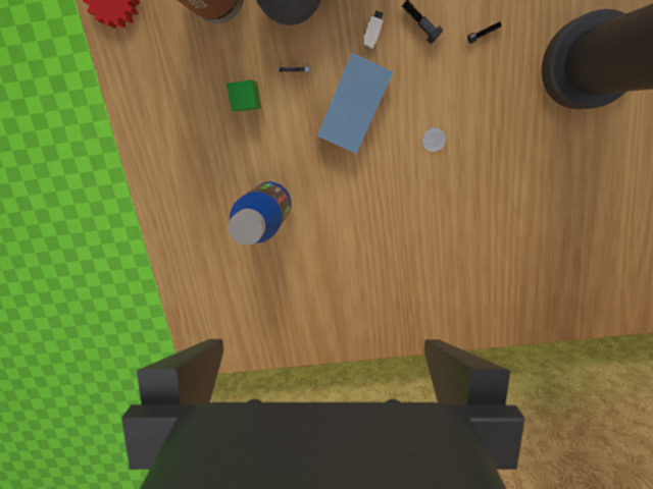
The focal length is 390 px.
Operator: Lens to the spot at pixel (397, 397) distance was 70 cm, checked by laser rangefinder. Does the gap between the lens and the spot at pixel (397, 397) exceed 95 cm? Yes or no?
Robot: no
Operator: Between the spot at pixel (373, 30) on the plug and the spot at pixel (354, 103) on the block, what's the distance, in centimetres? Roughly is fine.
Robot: 9 cm
